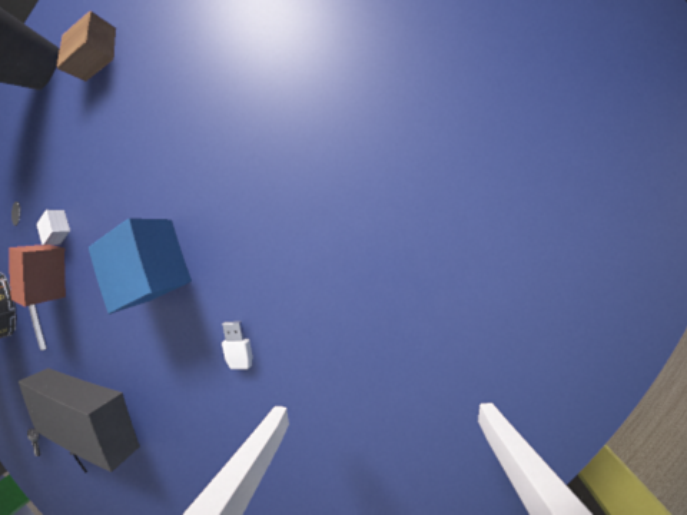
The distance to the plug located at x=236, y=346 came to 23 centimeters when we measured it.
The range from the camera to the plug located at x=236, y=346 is 23 centimeters.
